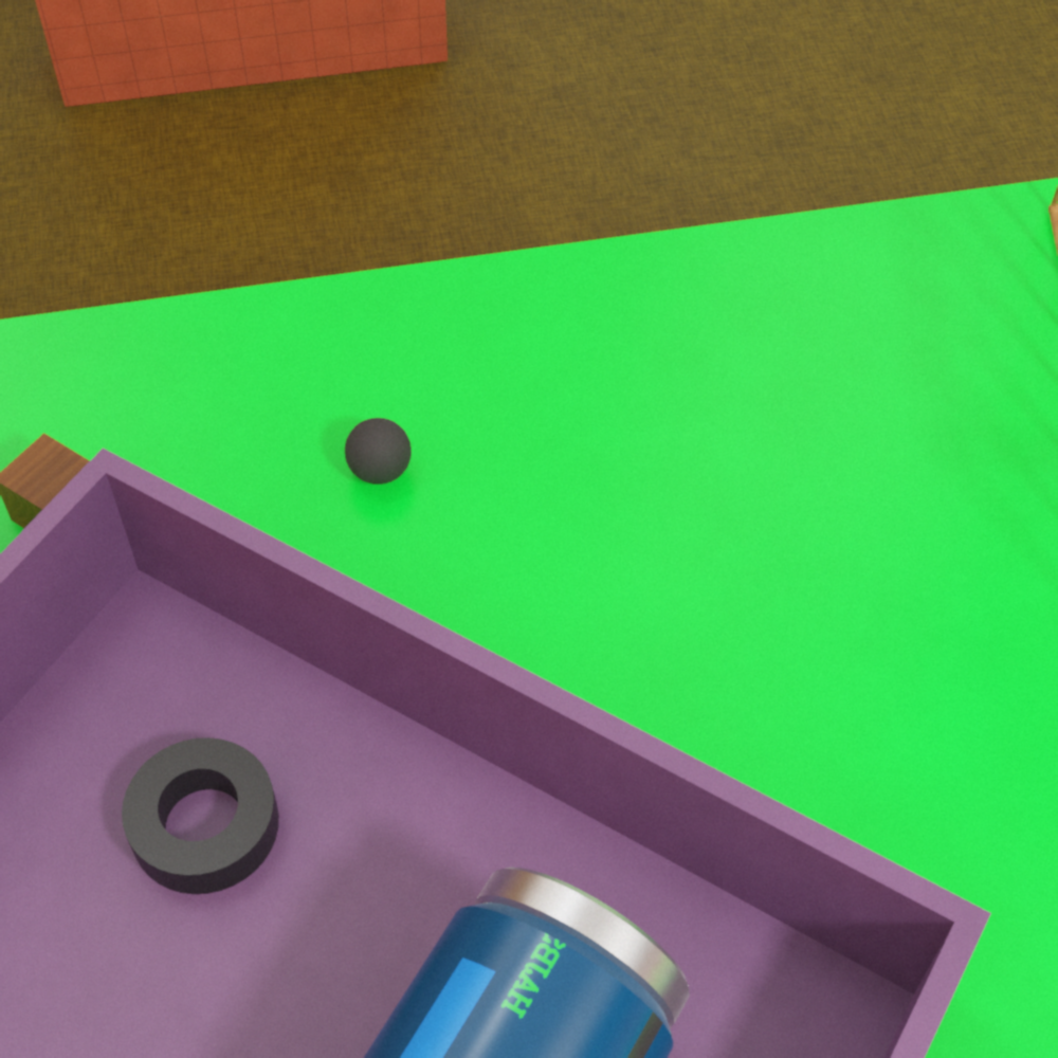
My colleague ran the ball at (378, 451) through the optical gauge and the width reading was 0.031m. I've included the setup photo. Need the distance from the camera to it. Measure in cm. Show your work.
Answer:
Real size = 3.1 cm (as stated)
Opposite edges: (344, 451), (411, 451)
Apparent size = 411 - 344 = 67 px
Focal length: about 1640 px
Distance from the camera = focal length * real size / apparent size = 1640 * 3.1 / 67 = 75.9 cm
